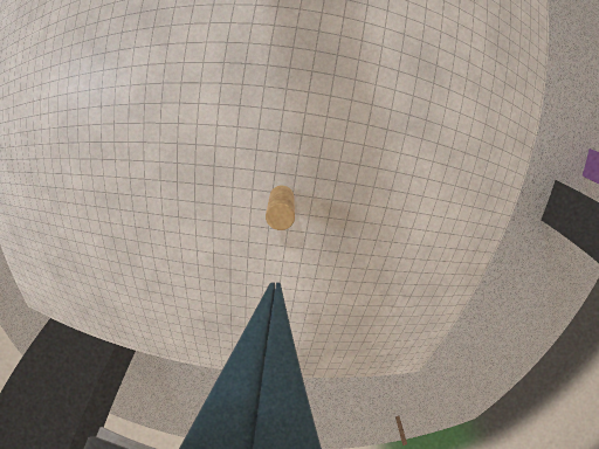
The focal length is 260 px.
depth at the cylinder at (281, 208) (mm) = 189
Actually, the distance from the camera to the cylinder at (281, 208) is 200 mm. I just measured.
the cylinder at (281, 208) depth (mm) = 200
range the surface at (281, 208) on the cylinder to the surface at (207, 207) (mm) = 93
